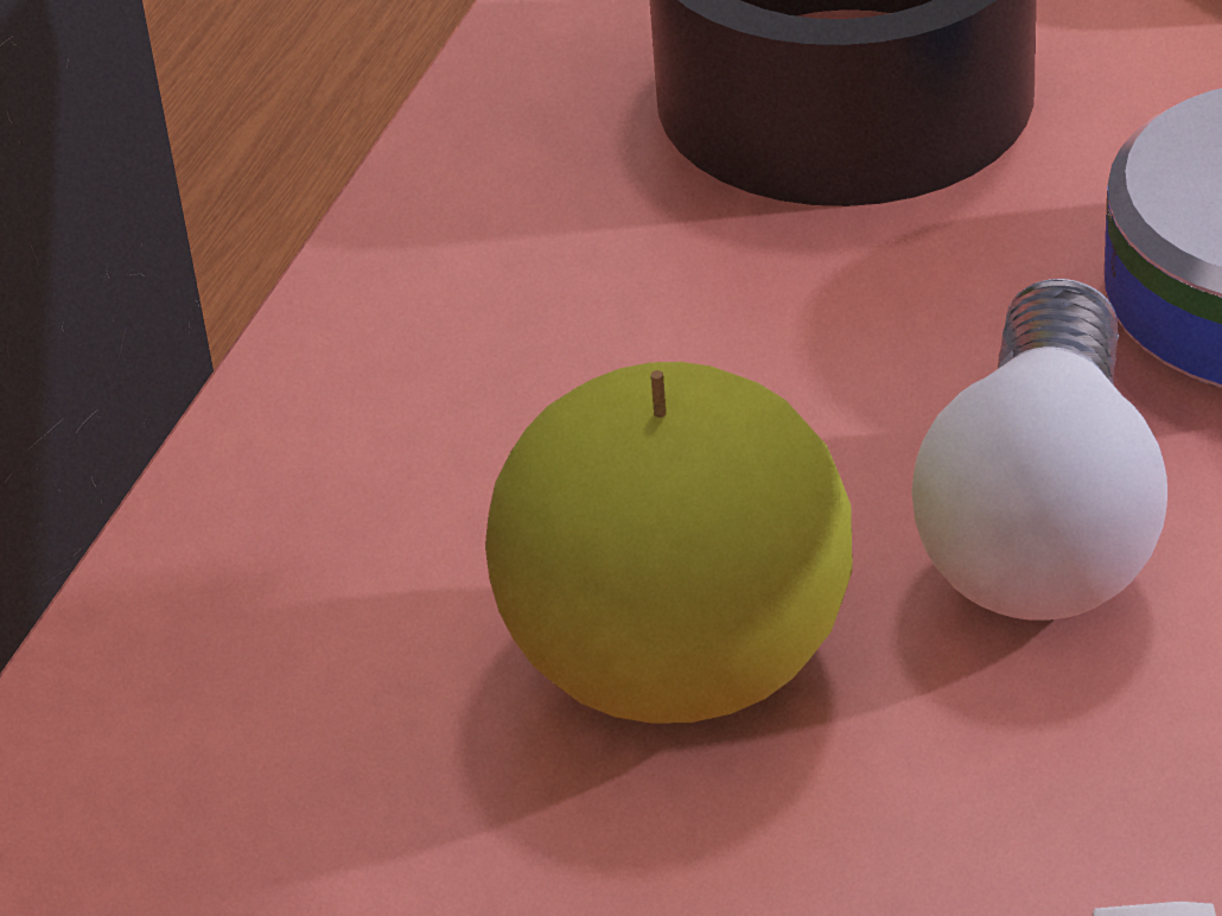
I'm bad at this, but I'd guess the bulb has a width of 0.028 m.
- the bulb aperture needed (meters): 0.05
